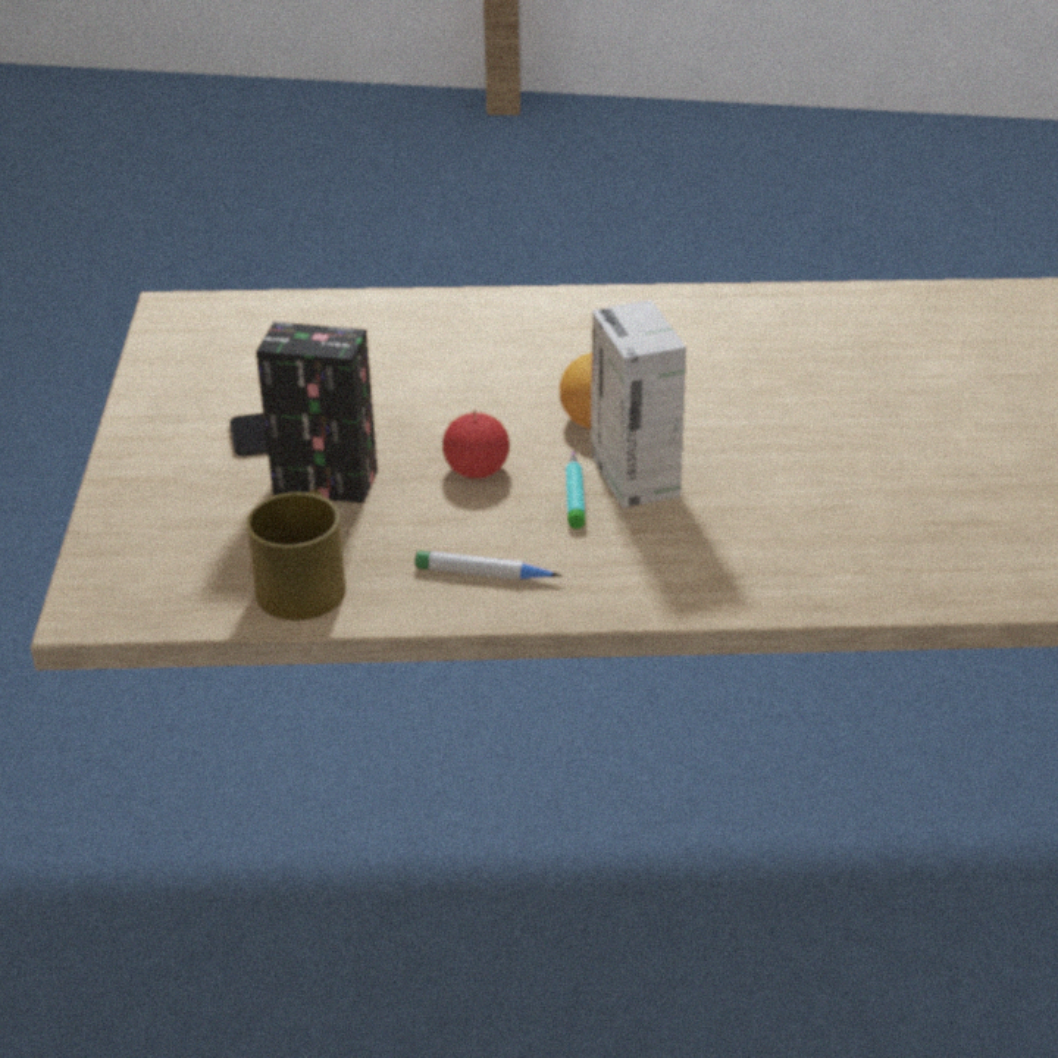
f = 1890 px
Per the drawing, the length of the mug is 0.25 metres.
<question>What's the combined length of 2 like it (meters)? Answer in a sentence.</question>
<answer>It works out to 0.5 metres.</answer>
